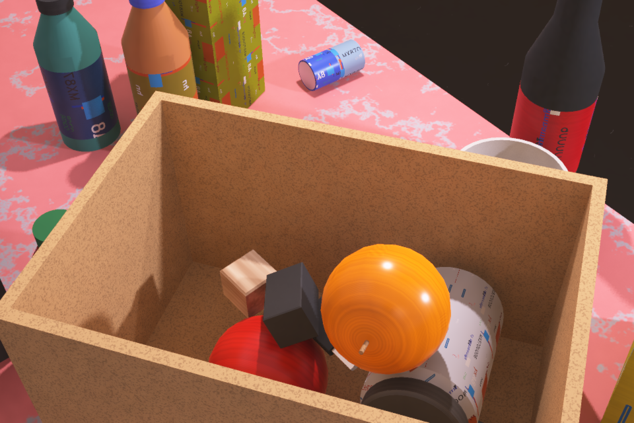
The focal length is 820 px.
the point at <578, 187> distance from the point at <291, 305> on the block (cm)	18.8
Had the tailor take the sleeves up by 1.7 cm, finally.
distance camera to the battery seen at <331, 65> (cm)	82.1
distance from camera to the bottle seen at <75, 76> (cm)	71.8
